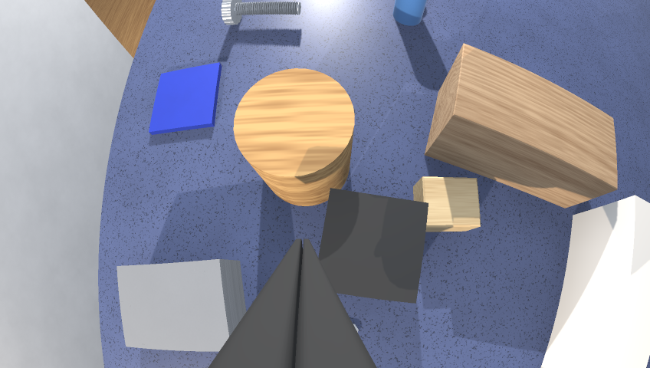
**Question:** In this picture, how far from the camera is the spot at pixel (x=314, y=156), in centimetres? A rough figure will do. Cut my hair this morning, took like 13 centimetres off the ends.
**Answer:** approx. 13 centimetres

